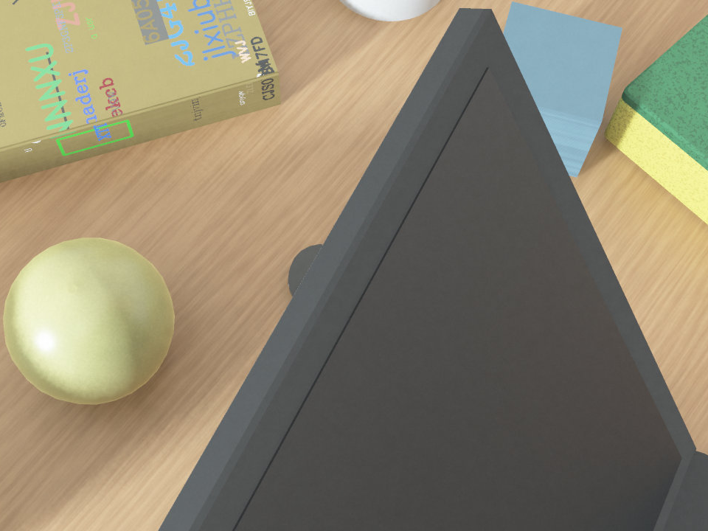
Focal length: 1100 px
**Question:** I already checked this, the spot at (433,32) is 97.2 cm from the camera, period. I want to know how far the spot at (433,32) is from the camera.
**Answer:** 97.2 cm

